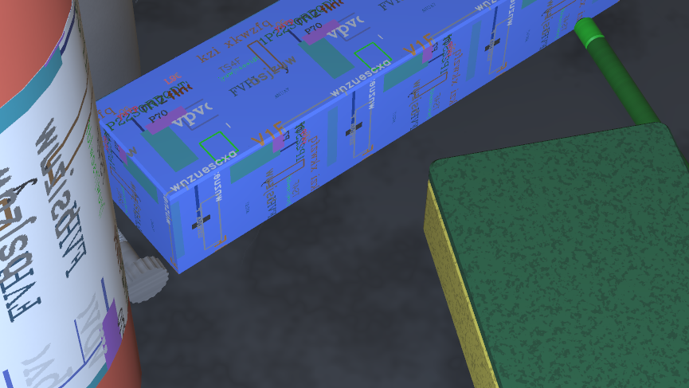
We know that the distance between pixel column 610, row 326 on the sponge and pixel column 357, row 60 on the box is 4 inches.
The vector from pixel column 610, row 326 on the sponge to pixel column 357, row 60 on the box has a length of 4 inches.
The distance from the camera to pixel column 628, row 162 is 16 inches.
